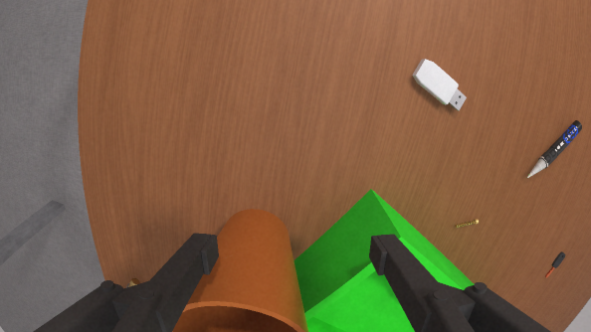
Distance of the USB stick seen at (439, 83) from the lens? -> 15.4 centimeters.
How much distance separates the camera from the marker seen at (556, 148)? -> 16.8 centimeters.
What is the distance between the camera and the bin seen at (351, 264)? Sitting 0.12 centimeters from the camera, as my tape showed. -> I think there's been a mix-up: it looks like 14.8 centimeters, not 0.12 centimeters.
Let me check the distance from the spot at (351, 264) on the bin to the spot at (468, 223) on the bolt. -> 13 centimeters.
